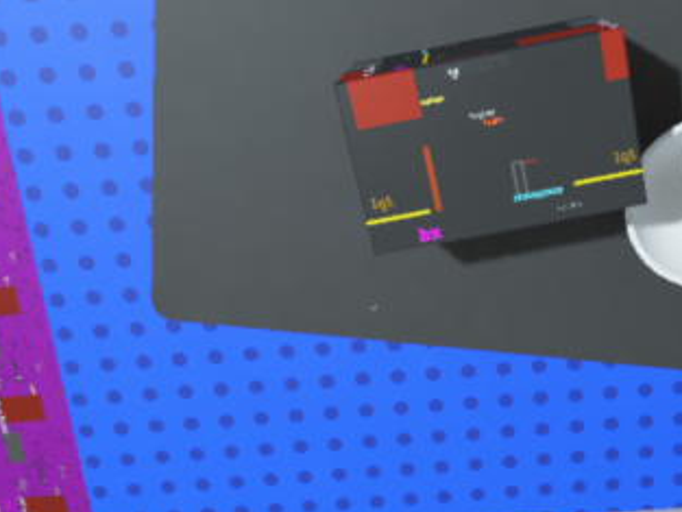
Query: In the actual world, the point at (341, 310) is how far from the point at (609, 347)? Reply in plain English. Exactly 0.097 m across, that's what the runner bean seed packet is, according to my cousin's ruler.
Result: I get 0.148 m.
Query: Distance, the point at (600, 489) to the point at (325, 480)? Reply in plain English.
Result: Roughly 0.159 m.
